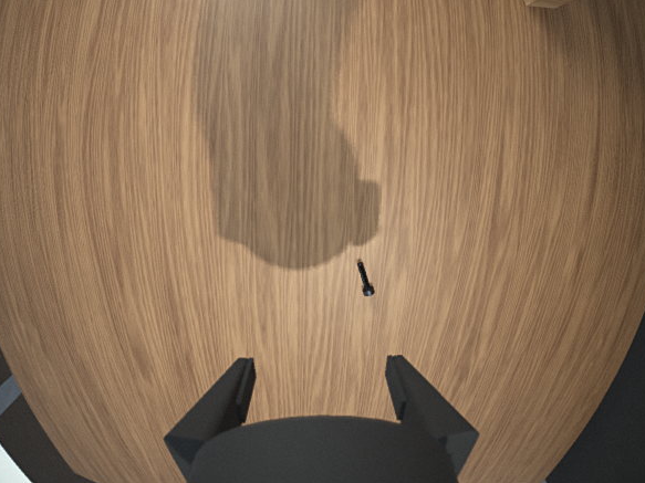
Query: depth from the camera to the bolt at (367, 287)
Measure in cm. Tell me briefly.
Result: Around 24.5 centimetres.
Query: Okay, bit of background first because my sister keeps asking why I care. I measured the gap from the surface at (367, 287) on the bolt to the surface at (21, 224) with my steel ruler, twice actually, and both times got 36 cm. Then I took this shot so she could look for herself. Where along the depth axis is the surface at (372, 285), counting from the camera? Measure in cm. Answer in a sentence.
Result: The camera is 24 centimetres from the surface at (372, 285).
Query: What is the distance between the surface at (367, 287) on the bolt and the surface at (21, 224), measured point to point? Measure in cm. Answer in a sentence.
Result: It's 36 centimetres.
